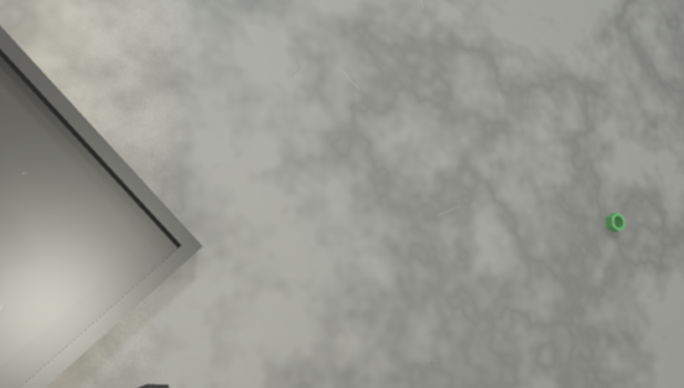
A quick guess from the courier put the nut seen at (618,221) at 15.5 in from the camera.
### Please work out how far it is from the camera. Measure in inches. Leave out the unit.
14.7

